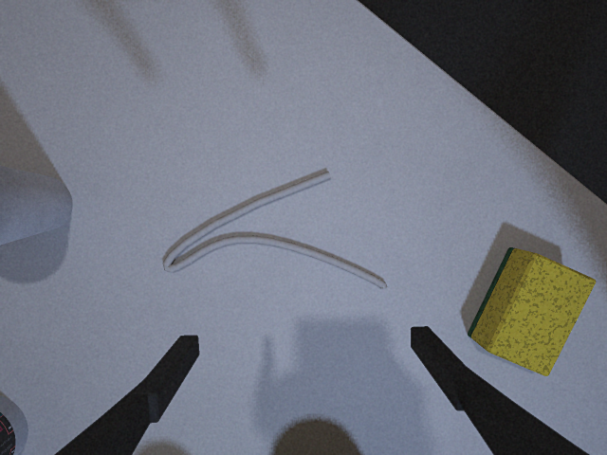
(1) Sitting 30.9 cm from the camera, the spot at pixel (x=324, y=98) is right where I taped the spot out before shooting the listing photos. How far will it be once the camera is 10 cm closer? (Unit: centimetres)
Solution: 20.9
